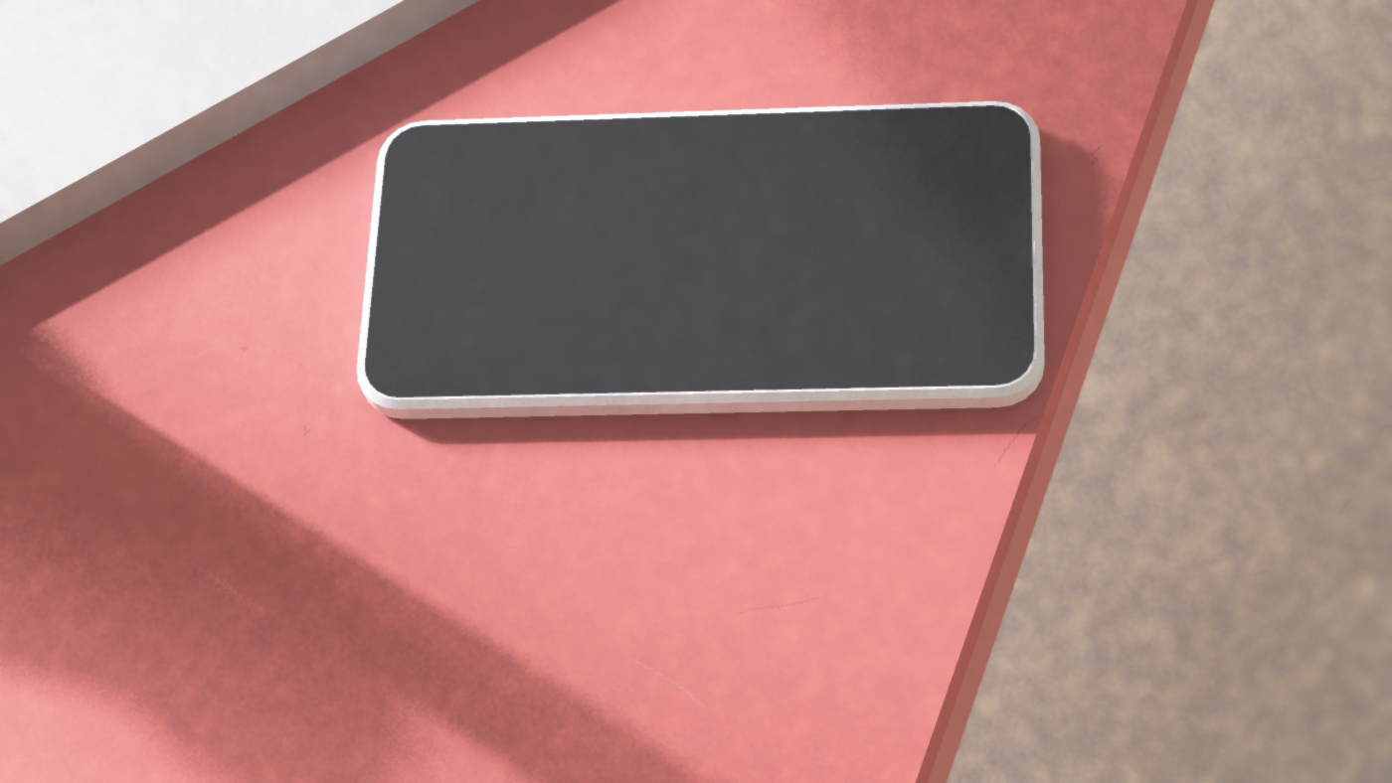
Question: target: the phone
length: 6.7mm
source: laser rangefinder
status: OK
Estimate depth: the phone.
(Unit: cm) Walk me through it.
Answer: 6.7mm can't be right, so I'll go by the picture.
True size ≈ 14.2 cm
Opposite edges: (367, 266), (1041, 253)
Size in the image = sqrt((1041 - 367)^2 + (266 - 253)^2) = 674 px
Focal length ≈ 2630 px
Distance from the camera = focal length * true size / size in the image = 2630 * 14.2 / 674 = 55.4 cm
